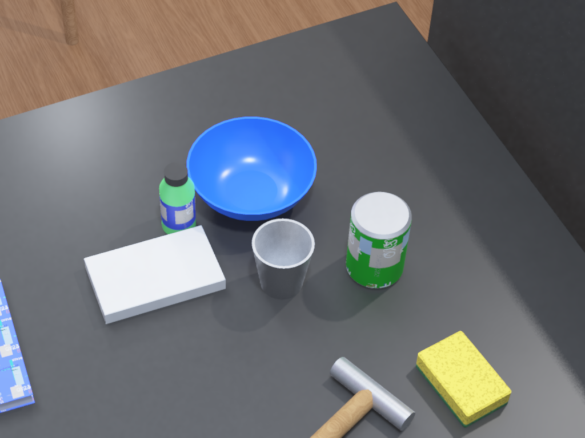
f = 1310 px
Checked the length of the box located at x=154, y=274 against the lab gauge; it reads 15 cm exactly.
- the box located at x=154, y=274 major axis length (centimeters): 15
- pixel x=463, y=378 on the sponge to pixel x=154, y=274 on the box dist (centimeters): 39
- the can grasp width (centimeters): 7
